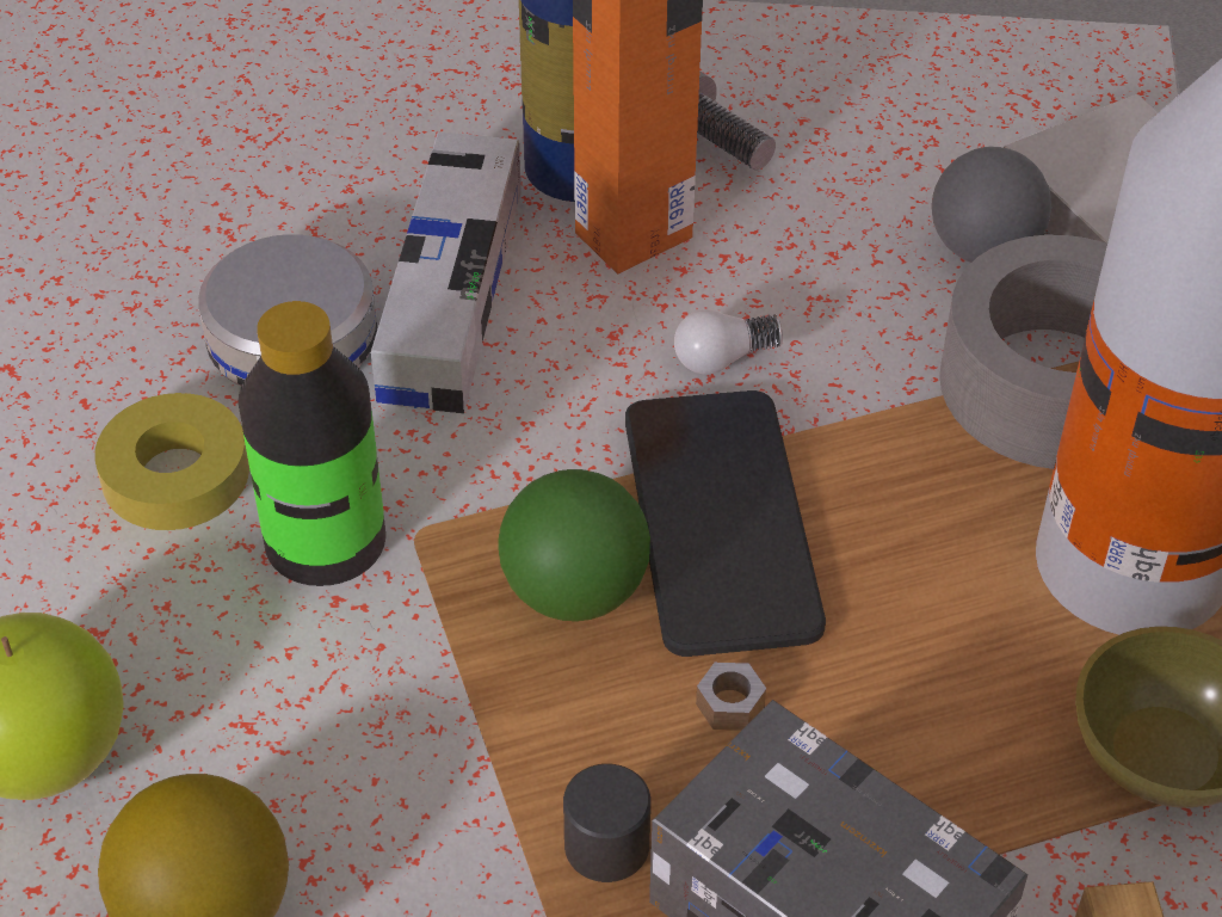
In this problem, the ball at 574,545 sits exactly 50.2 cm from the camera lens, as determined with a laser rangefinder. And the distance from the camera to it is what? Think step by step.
Distance from the camera ≈ 50.2 cm (your figure)
There's nothing to calculate: the depth is 50.2 cm.
